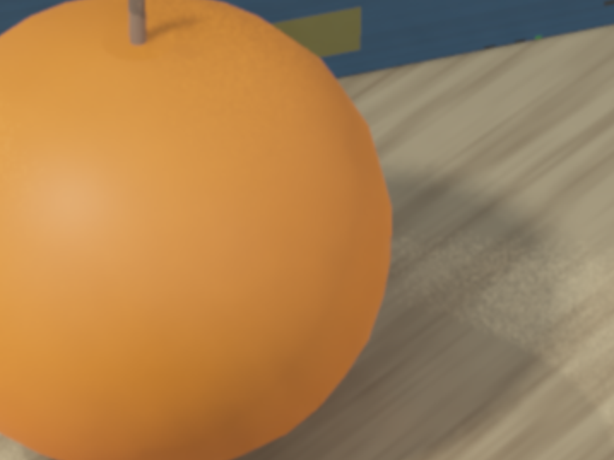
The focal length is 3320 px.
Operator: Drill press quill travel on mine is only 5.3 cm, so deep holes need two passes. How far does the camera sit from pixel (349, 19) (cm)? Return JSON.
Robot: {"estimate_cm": 59.8}
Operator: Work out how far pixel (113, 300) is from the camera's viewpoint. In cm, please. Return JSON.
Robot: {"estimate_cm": 47.1}
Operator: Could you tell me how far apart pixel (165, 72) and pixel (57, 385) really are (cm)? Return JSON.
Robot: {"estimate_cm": 4.8}
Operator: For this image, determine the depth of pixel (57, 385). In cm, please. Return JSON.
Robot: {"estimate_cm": 47.9}
